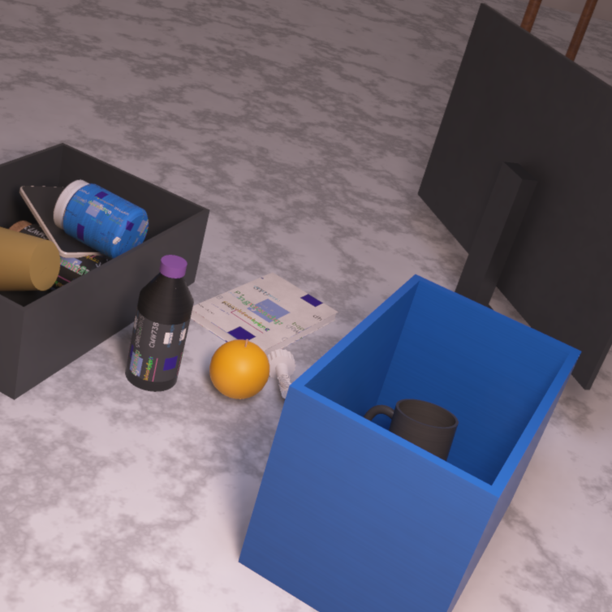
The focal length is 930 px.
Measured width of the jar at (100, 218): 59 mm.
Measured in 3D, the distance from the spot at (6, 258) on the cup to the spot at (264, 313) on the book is 293 mm.
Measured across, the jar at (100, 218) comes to 59 mm.
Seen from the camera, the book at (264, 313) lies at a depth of 1066 mm.
